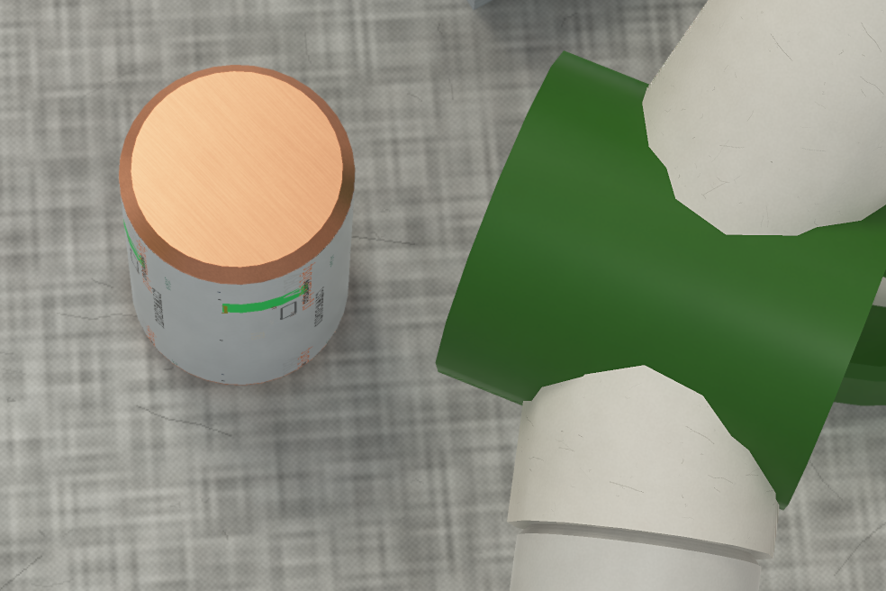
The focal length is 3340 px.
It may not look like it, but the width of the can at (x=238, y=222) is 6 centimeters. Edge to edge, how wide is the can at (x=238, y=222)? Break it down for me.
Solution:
Real size = 6.0 cm (given)
No estimate is needed, so the answer is 6.0 cm.
